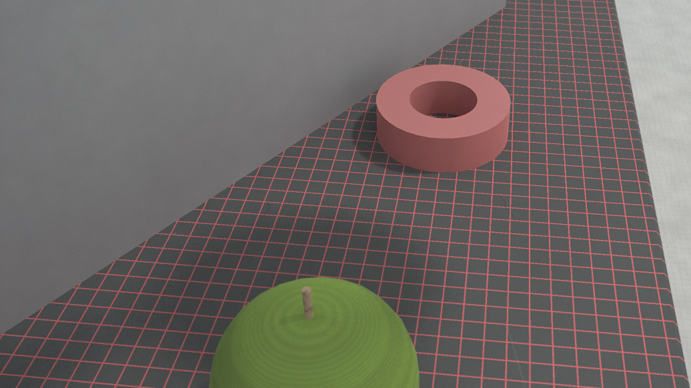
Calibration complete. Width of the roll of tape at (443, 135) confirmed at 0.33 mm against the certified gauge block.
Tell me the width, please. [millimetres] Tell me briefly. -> That 0.33 mm doesn't fit this picture. I'd estimate 60 mm.
